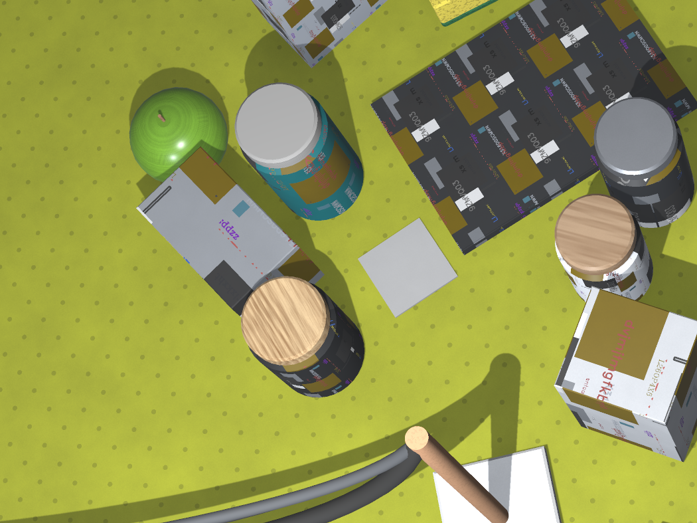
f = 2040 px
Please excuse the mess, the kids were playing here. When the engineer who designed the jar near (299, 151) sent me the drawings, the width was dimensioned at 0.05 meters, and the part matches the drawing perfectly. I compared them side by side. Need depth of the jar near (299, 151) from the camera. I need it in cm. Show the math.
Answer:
True span = 5.0 cm (from the question)
Edges: (263, 178), (334, 124)
Span in the image = √((334 − 263)² + (178 − 124)²) = 89 px
Distance = focal length × true span / span in the image = 2040 × 5.0 / 89 = 114.6 cm
